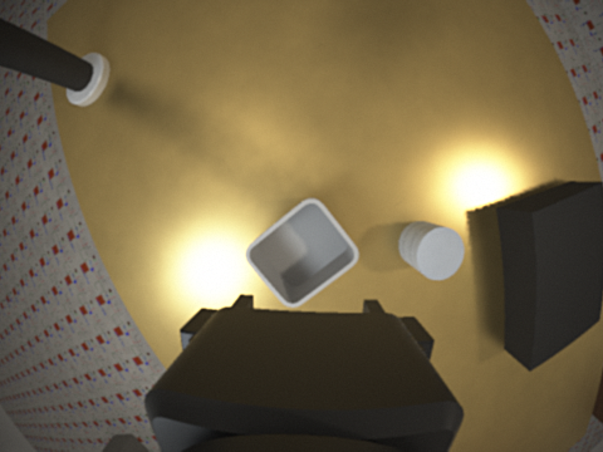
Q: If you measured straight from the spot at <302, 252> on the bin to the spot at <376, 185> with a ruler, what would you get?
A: ~125 millimetres
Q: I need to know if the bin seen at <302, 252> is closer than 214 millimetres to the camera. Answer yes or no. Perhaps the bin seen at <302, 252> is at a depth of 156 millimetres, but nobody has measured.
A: no
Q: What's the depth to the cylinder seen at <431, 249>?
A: ~278 millimetres
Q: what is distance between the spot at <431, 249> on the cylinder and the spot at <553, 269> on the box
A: ~199 millimetres
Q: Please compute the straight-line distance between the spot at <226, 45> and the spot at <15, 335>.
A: ~2514 millimetres
